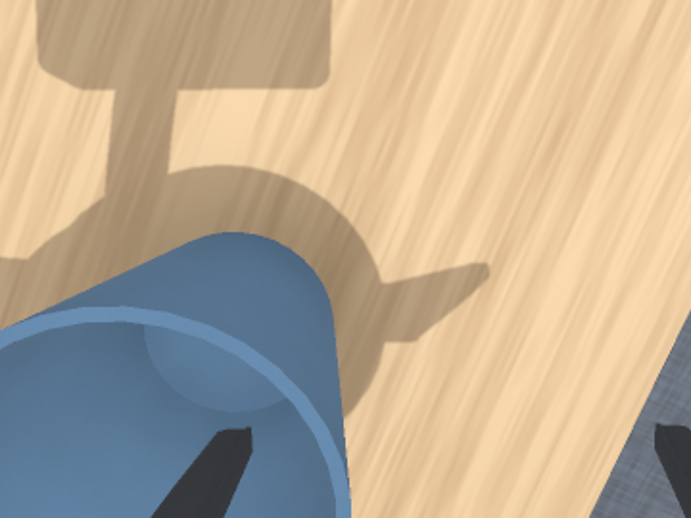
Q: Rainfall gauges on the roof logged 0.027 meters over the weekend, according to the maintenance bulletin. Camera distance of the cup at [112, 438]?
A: approximately 0.253 meters
